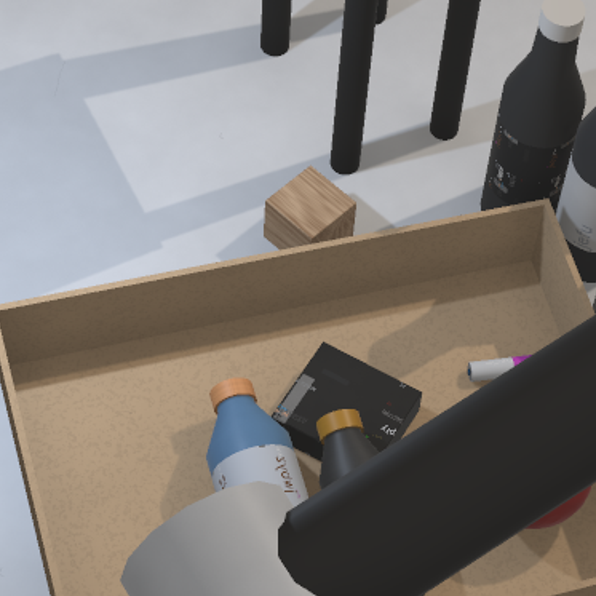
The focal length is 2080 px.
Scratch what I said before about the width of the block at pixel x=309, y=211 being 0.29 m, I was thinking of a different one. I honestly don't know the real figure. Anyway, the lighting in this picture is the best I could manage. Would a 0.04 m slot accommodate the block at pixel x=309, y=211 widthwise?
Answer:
No.
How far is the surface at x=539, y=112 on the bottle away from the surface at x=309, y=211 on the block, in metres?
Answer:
0.19 m.
